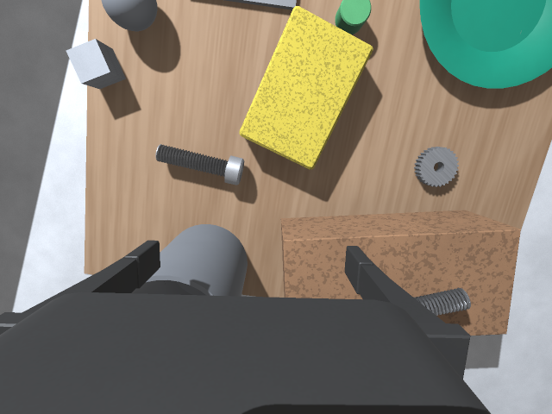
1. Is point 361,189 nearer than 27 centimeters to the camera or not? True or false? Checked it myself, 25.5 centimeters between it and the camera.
True.
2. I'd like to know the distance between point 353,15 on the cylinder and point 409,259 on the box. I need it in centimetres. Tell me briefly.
Straight line: 17.6 centimeters.
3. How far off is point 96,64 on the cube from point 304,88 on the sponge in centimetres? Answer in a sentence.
It comes to 15 centimeters.
